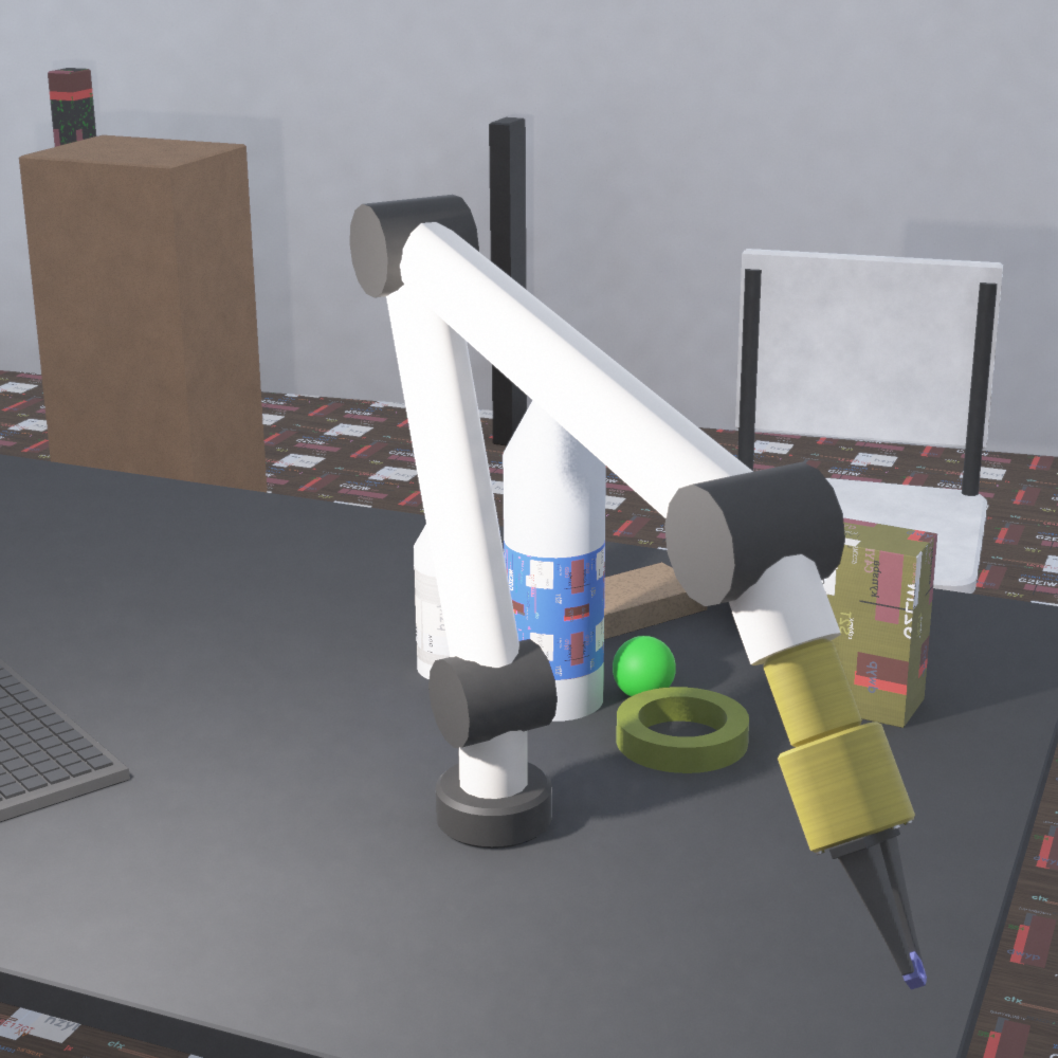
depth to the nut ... 96.8 cm
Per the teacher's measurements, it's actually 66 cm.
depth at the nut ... 66 cm
